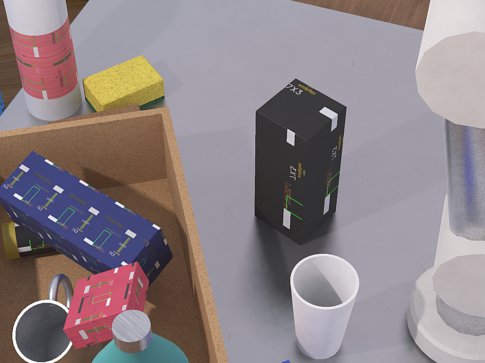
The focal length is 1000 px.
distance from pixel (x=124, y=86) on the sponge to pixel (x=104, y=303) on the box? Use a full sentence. The segment joining pixel (x=124, y=86) on the sponge and pixel (x=104, y=303) on the box has a length of 44.1 centimeters.
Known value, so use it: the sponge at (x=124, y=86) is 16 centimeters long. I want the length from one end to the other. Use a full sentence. The overall length of the sponge at (x=124, y=86) works out to 16 centimeters.
